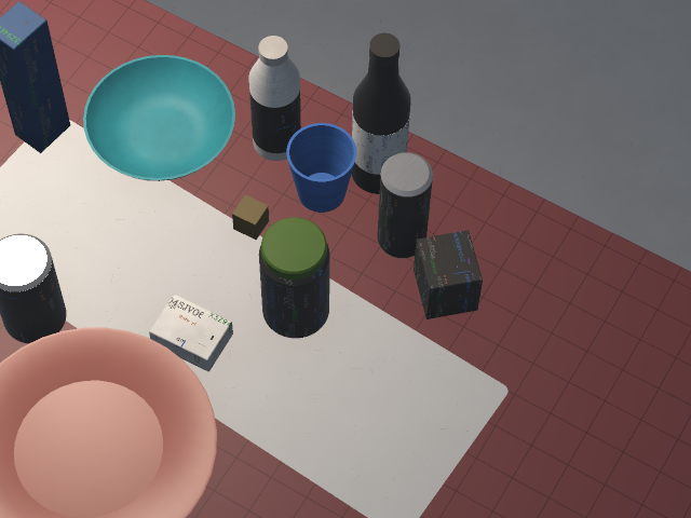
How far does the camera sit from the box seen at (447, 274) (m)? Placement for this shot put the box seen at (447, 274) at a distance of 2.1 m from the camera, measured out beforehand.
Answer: 2.1
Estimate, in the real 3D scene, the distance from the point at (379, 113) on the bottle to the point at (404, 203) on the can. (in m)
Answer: 0.11
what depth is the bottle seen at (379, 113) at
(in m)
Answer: 2.1
